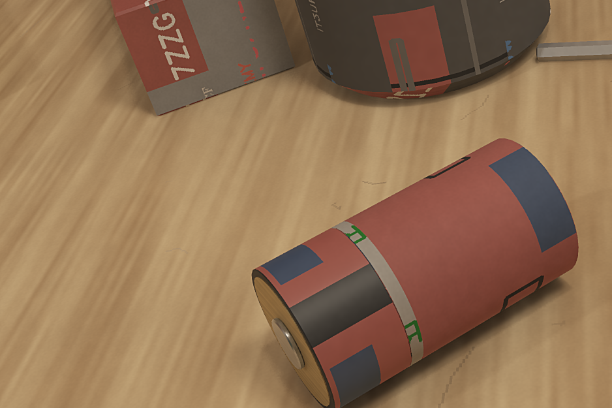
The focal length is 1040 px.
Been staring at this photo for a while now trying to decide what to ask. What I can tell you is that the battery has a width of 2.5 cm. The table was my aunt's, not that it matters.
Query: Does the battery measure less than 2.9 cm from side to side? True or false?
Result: true
